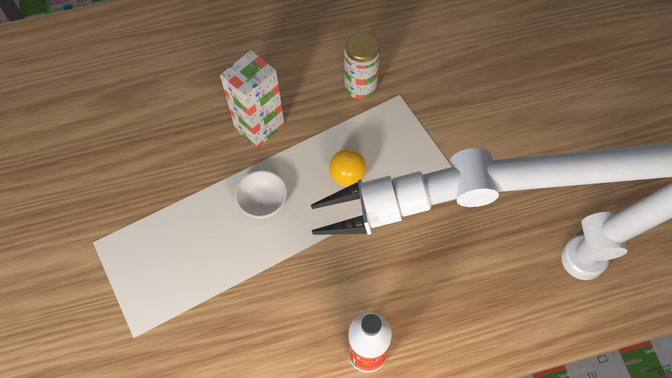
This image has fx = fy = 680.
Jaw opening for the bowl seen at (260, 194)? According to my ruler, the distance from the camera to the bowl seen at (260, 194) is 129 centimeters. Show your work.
Depth ≈ 129.0 cm (your figure)
Endpoints: (235, 194), (286, 194)
Size in pixels = 286 − 235 = 51 px
True size = depth × size in pixels ÷ focal length = 129.0 × 51 ÷ 680 = 9.7 cm
